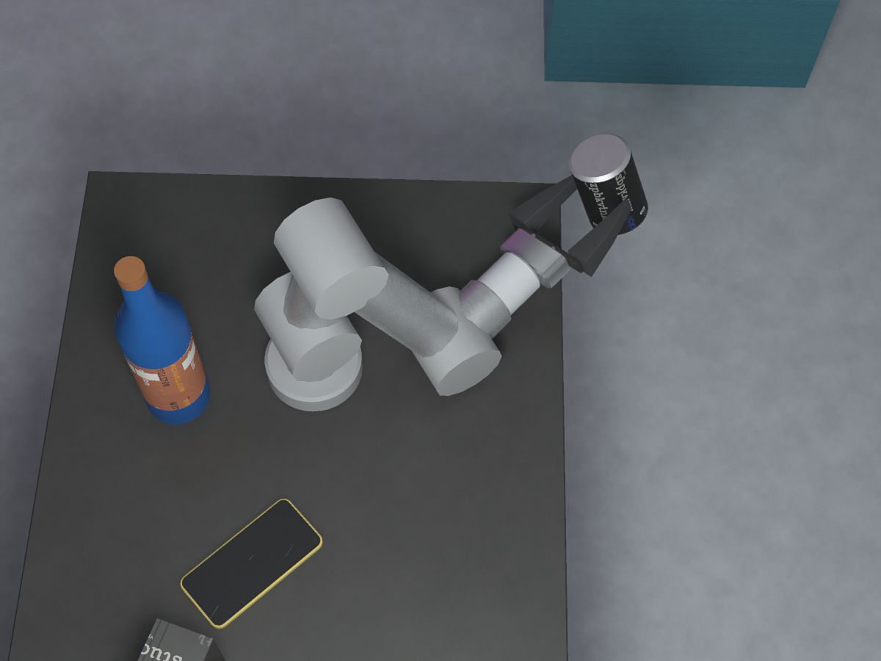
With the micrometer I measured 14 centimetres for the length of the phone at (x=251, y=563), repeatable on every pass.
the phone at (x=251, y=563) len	14 centimetres
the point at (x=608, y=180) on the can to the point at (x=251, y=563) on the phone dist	55 centimetres
